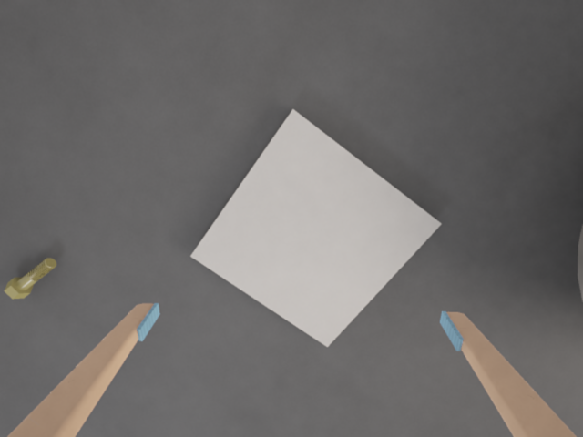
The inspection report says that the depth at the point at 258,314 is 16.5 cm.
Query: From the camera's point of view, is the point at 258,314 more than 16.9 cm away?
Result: no
